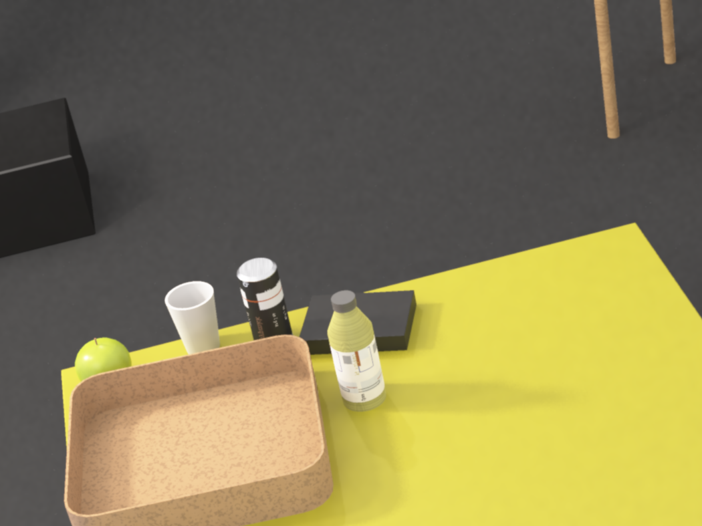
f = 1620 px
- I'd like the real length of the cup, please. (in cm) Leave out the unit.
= 9
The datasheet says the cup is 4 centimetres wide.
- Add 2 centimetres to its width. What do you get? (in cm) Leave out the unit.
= 6
